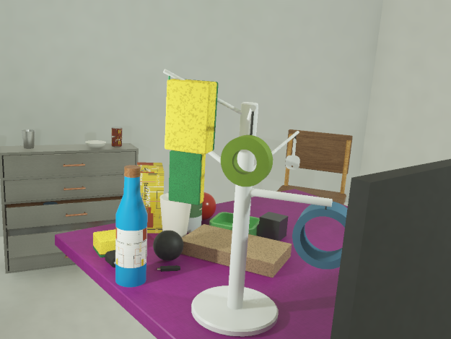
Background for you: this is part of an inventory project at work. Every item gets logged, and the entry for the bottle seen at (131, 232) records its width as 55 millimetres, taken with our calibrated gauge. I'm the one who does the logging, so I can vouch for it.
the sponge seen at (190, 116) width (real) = 72 millimetres
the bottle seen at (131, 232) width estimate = 55 millimetres
